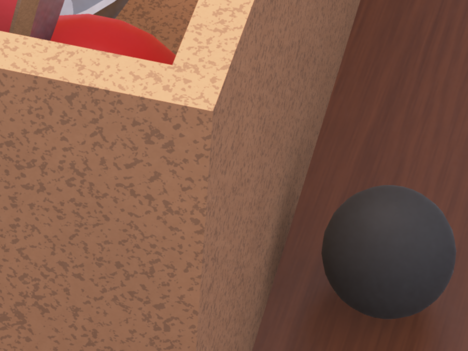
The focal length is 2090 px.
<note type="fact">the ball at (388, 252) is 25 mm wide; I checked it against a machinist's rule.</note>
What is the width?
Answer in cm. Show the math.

Real span = 2.5 cm (given)
So the width is 2.5 cm.
